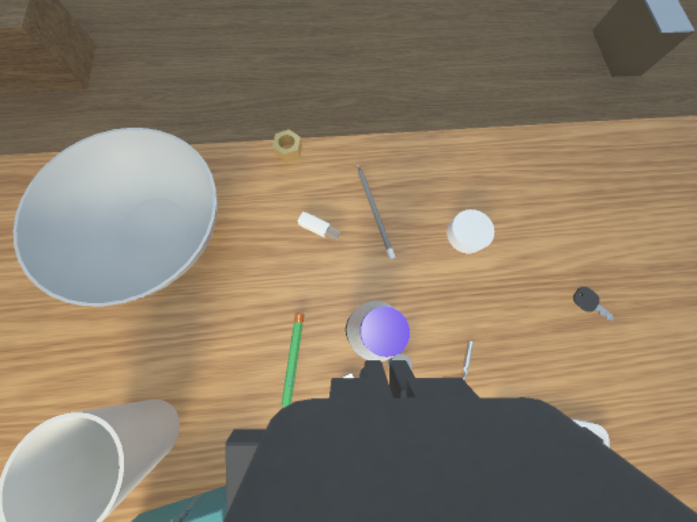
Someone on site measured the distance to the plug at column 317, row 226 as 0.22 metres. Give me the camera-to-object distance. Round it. 0.22 metres
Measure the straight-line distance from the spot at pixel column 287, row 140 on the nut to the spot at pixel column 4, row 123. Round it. 1.31 metres
